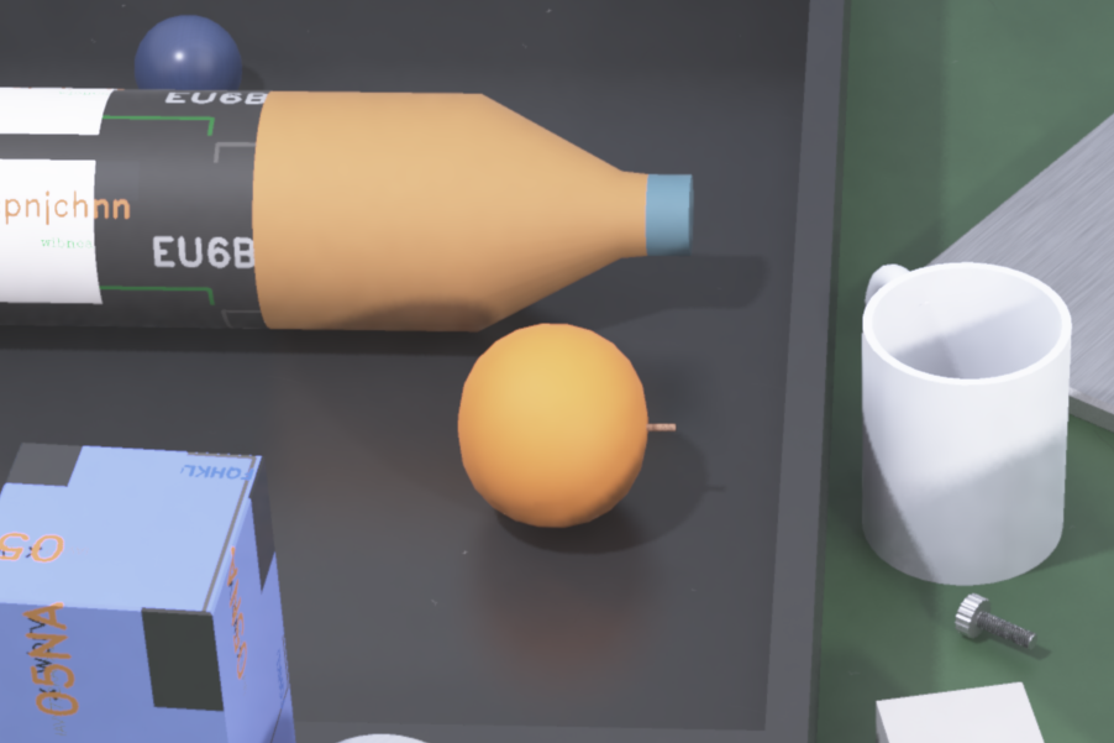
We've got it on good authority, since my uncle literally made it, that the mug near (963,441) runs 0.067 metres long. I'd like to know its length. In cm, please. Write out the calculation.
Actual size = 6.7 cm (given)
There's nothing to calculate: the length is 6.7 cm.
